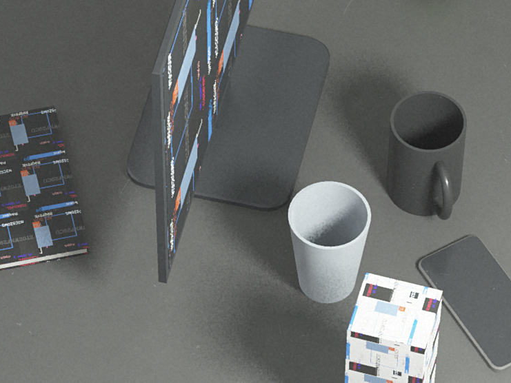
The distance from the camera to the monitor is 11 feet.
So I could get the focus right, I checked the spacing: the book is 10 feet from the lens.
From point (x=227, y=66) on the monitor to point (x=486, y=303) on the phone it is 1 foot.
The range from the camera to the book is 10 feet.
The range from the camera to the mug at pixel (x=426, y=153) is 10 feet.
